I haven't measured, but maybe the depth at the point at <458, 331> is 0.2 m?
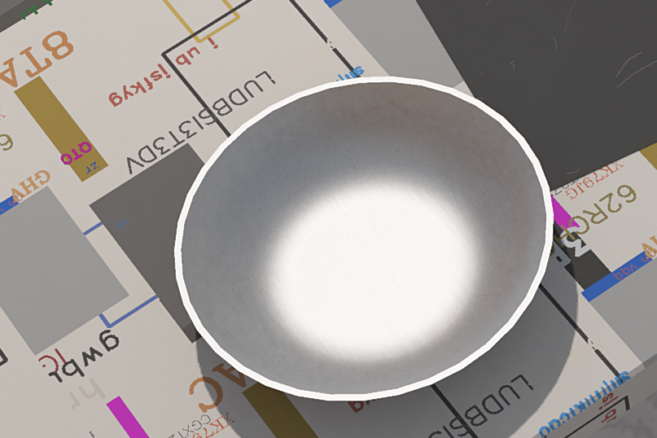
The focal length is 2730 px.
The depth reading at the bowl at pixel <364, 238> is 1.3 m.
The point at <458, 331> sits 1.2 m from the camera.
